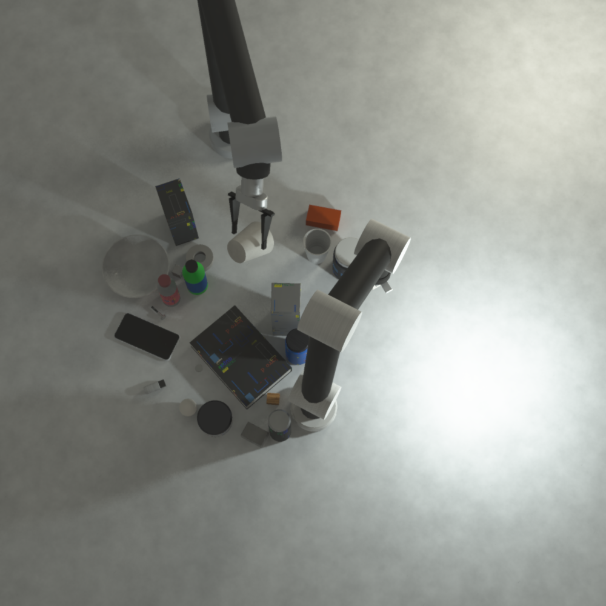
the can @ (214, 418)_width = 0.08 m
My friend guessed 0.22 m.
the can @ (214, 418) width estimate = 0.08 m
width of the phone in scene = 0.07 m
